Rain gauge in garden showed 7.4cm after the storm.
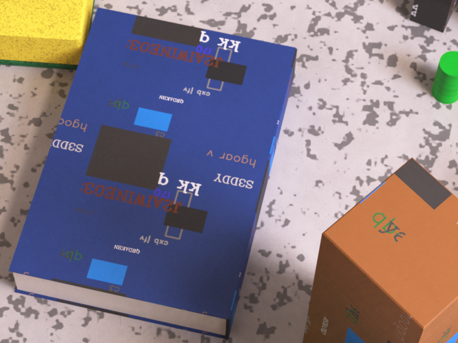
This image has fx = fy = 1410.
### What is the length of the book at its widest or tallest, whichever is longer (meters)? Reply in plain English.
The true length of the book, not its pixel size, is 0.21 m.

